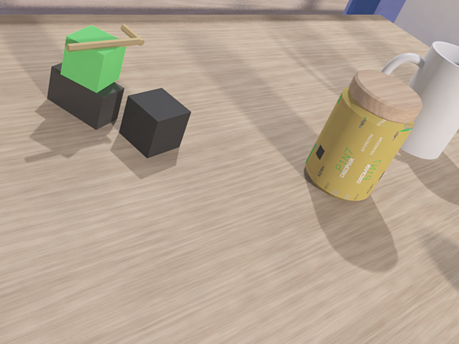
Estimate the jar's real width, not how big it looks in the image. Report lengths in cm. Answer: approx. 6.5 centimetres
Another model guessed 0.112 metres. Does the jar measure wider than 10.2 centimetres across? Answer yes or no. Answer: no
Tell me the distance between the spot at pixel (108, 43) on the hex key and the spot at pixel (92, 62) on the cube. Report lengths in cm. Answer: approx. 1.9 centimetres
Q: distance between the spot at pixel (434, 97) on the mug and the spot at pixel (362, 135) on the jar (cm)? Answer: approx. 17.1 centimetres
